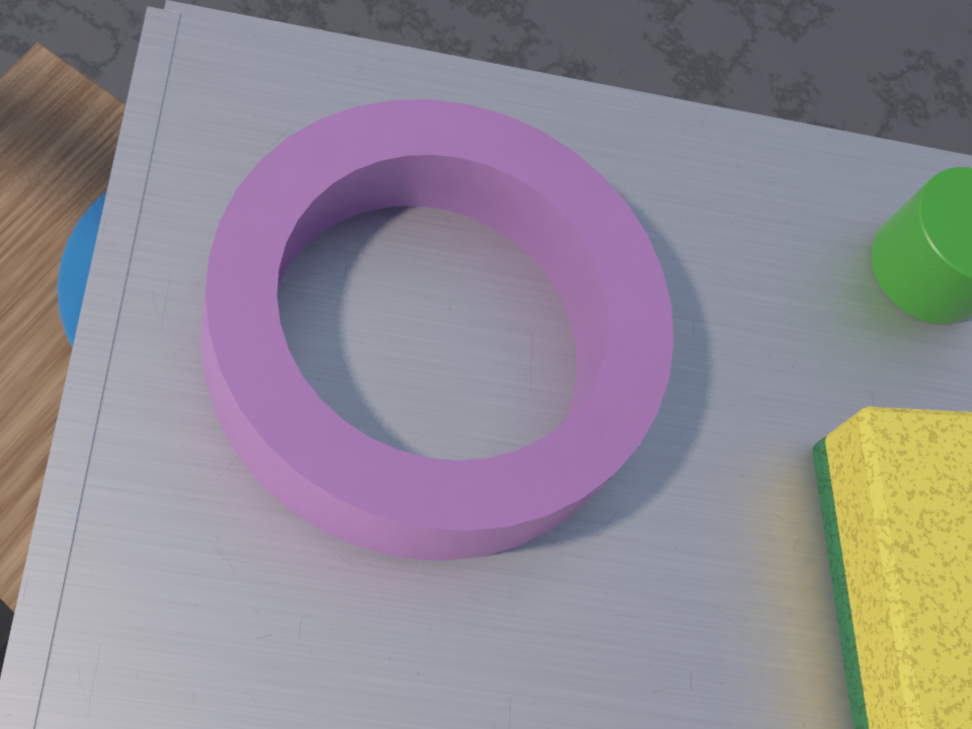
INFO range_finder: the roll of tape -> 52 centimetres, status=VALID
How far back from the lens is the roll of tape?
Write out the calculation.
Depth = 52.0 cm, as given
Answer: 52.0 cm
